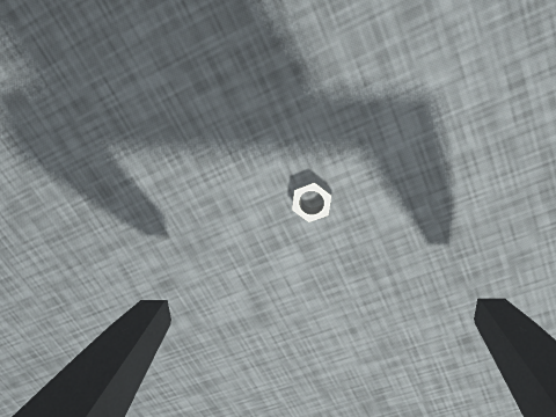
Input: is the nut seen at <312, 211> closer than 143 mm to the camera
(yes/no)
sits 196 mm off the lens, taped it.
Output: no
